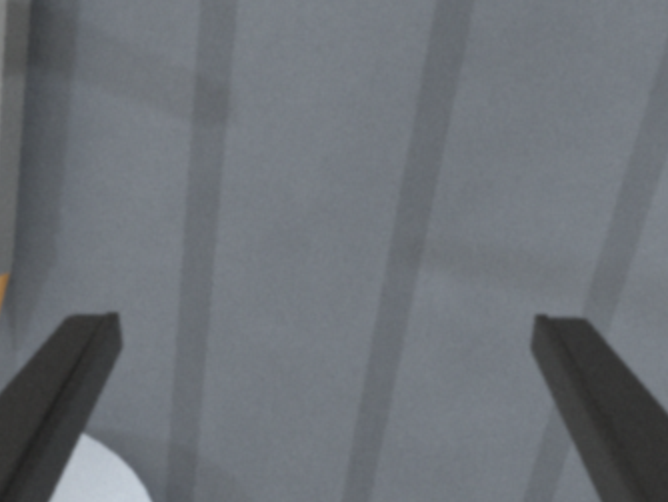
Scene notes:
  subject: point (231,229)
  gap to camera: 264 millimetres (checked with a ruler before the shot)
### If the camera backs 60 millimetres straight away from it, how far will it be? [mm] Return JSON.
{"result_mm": 324}

